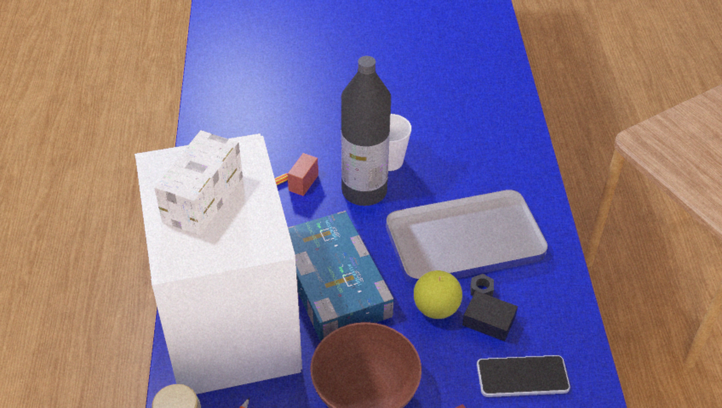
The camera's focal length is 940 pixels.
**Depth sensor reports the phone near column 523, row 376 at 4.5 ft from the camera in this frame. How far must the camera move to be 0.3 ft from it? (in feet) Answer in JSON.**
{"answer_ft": 4.2}

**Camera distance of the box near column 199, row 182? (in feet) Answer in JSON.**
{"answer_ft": 3.9}

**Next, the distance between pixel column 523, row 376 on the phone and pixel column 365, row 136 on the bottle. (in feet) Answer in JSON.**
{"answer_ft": 1.5}

